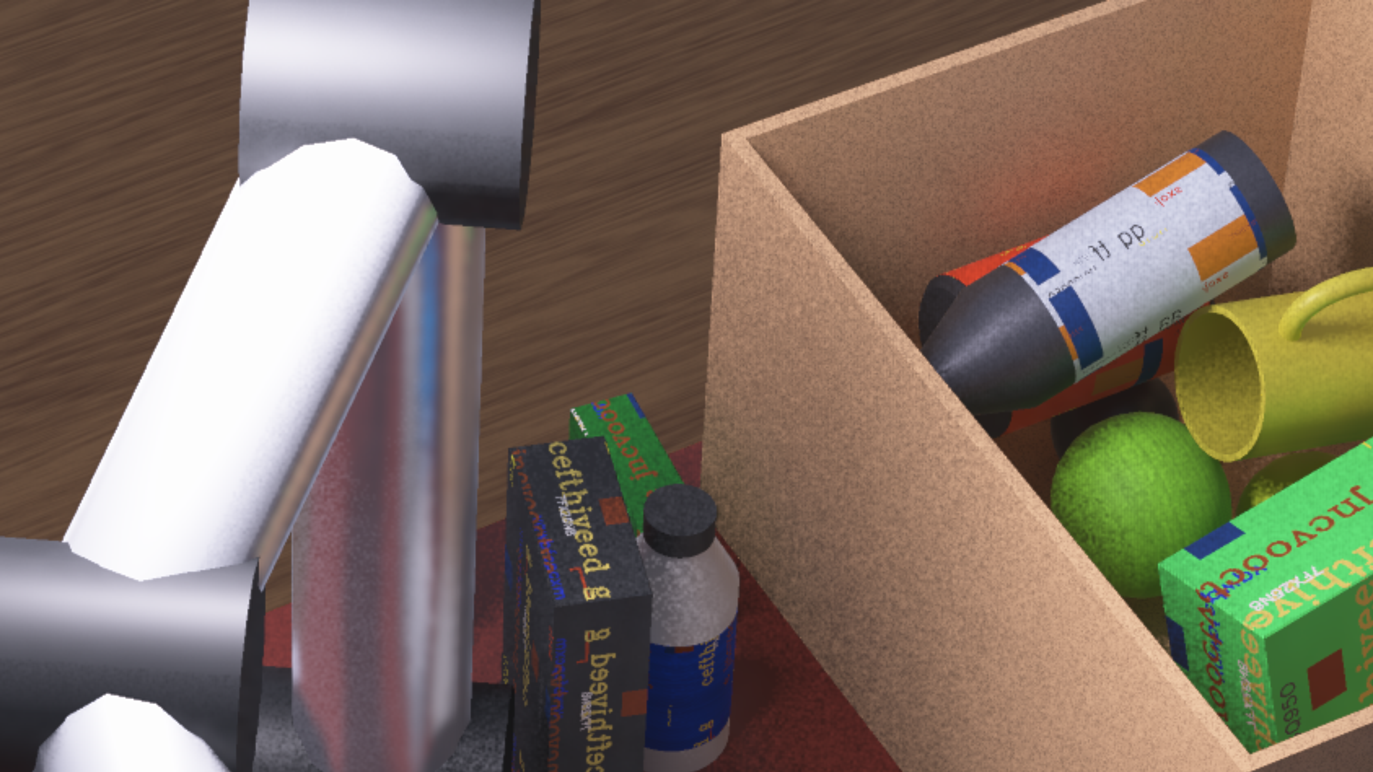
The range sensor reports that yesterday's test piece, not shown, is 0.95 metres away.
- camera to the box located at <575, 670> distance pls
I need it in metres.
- Approximately 2.45 metres
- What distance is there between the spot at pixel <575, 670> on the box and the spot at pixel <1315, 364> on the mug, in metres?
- Approximately 0.36 metres
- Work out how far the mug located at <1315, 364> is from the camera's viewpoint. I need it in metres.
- Approximately 2.59 metres
